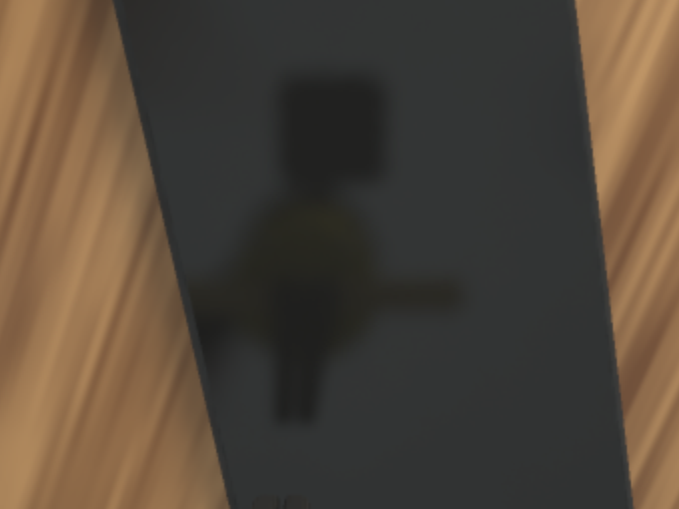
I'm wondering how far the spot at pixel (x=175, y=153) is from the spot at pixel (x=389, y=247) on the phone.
The 3D distance between the spot at pixel (x=389, y=247) on the phone and the spot at pixel (x=175, y=153) comes to 4.1 cm.
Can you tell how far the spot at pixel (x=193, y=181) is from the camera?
The scene depth at the spot at pixel (x=193, y=181) is 12.5 cm.
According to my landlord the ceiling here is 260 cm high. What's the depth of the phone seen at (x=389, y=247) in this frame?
In camera coordinates, the phone seen at (x=389, y=247) has a depth of 12.7 cm.
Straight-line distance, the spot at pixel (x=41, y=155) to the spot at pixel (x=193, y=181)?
As the crow flies, the spot at pixel (x=41, y=155) to the spot at pixel (x=193, y=181) is 3.1 cm.
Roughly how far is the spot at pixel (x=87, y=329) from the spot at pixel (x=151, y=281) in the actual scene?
Going straight from the spot at pixel (x=87, y=329) to the spot at pixel (x=151, y=281) covers 1.6 cm.
